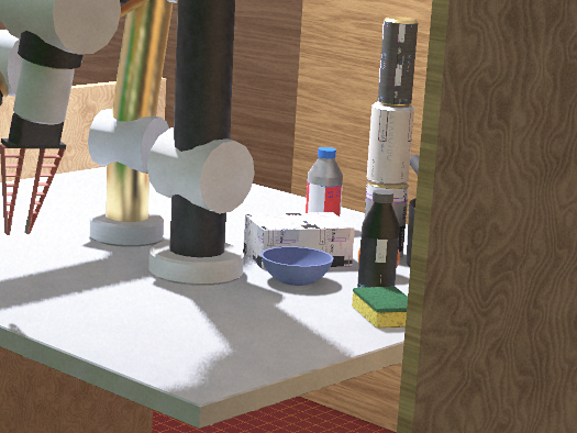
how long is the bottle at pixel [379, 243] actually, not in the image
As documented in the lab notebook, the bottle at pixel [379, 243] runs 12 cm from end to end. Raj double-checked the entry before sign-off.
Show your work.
Actual span ≈ 12.0 cm, as given
There's nothing to calculate: the length is 12.0 cm.
